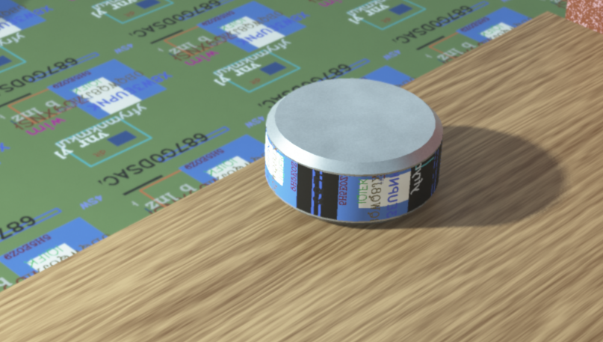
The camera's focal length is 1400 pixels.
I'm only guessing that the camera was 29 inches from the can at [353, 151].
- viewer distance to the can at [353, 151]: 25 inches
